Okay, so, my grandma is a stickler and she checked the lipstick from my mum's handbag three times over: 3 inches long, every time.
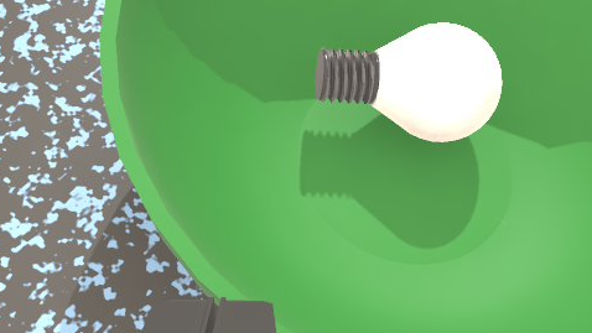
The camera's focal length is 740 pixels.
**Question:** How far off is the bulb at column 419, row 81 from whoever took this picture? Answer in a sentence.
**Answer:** Relative to the camera, the bulb at column 419, row 81 sits at a depth of 6.9 inches.

